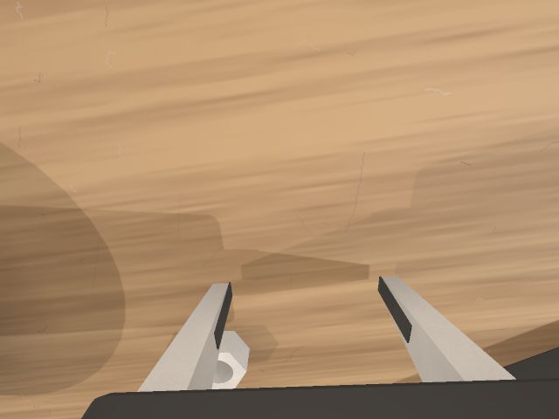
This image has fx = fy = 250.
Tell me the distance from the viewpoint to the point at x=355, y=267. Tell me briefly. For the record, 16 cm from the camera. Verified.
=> 16 cm from the camera.
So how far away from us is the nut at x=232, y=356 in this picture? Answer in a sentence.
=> That's 16 cm.
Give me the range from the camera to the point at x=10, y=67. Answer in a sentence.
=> That's 12 cm.
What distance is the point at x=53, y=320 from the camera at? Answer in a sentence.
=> That's 18 cm.
